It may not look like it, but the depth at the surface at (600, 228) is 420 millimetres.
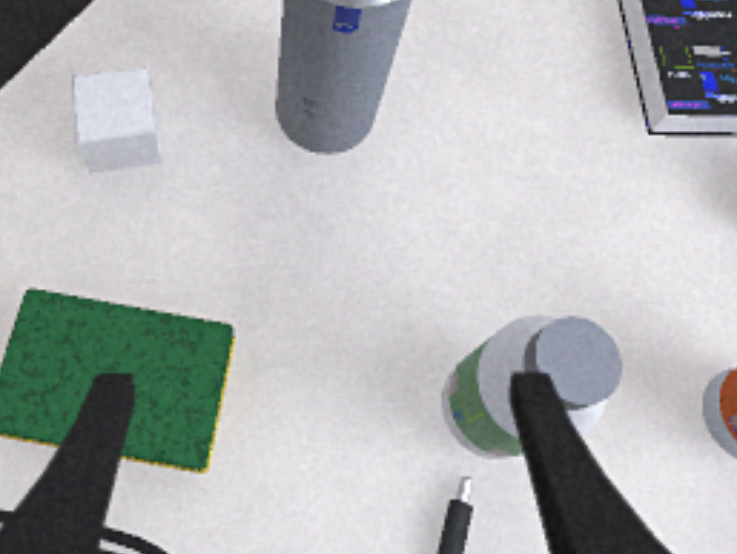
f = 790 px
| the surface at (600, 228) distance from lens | 420 millimetres |
